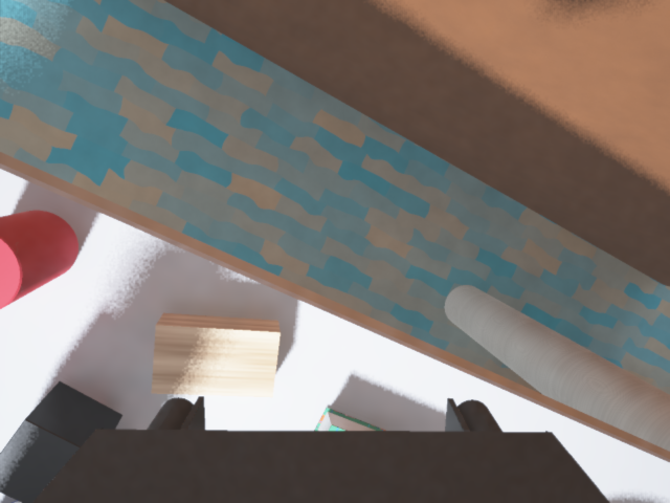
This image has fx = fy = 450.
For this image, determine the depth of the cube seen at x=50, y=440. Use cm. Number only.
20.2
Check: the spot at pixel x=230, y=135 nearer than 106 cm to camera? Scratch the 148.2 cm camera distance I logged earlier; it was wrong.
Yes
